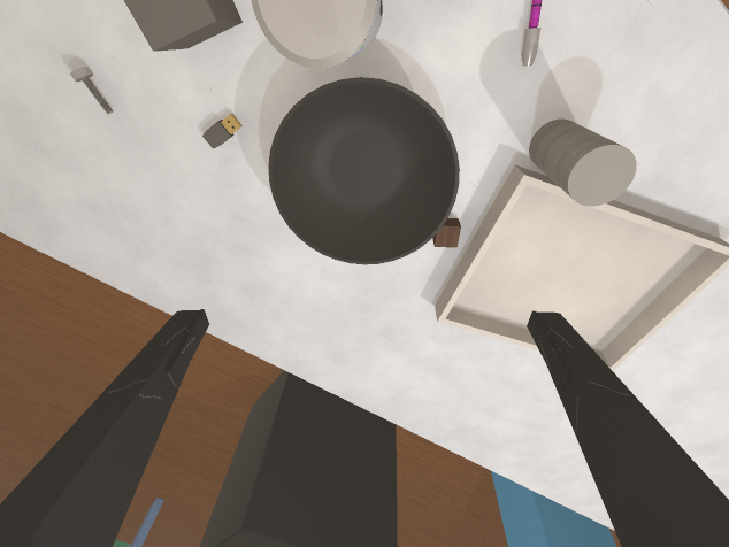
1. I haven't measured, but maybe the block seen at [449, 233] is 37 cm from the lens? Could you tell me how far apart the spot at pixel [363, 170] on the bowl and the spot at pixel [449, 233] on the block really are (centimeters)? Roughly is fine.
10
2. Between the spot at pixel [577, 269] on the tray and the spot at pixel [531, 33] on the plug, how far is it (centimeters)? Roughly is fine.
22
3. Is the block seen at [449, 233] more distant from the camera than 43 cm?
No
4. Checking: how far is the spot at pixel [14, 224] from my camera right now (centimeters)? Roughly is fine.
37
